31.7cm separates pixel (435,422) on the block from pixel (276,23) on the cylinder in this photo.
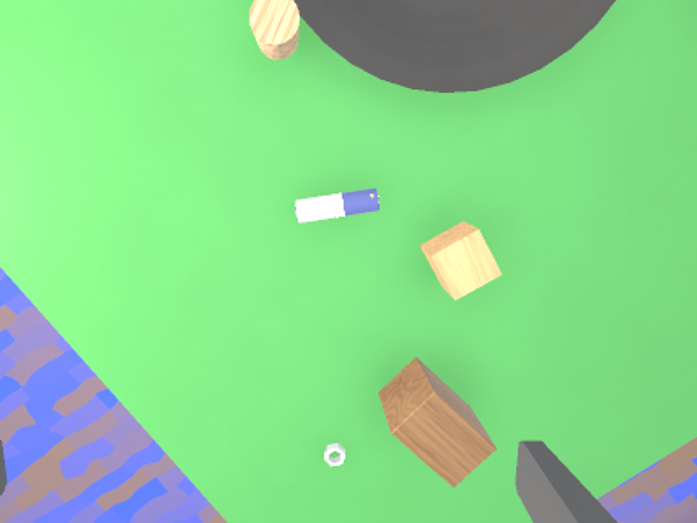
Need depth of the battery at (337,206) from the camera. 48cm
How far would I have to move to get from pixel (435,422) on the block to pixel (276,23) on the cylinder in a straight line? 31.7cm
